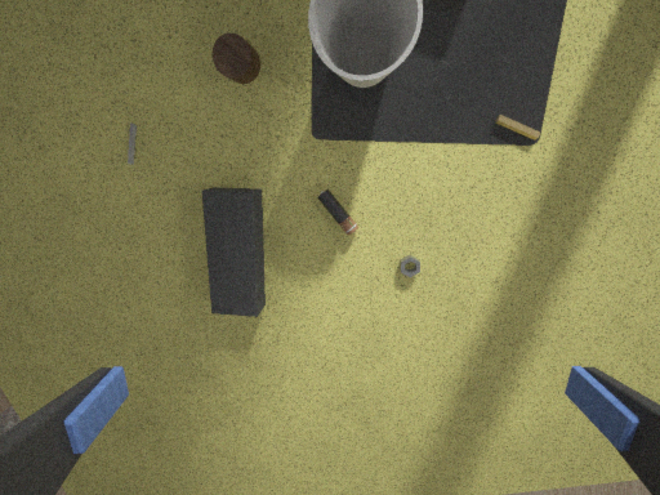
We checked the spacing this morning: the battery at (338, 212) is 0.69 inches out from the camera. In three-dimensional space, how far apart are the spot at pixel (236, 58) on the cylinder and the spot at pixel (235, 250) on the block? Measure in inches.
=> 6.8 inches
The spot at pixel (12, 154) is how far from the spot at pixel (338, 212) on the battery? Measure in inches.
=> 14.2 inches
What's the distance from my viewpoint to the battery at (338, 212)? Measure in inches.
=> 0.69 inches can't be right. It looks like about 12.9 inches.
